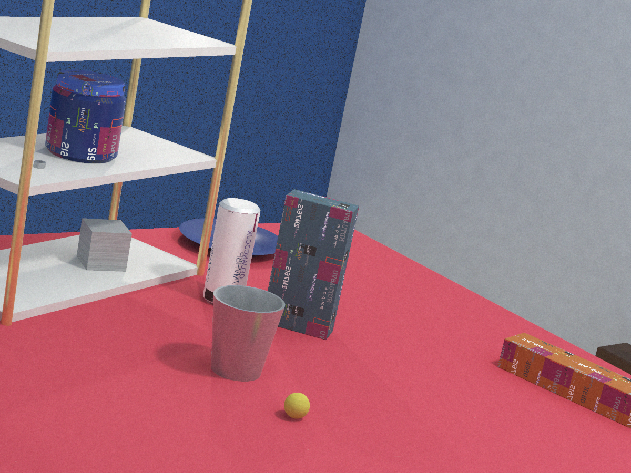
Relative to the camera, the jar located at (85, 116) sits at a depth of 155 cm.
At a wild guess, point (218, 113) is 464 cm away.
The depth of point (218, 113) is 458 cm.
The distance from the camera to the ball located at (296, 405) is 137 cm.
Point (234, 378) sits 145 cm from the camera.
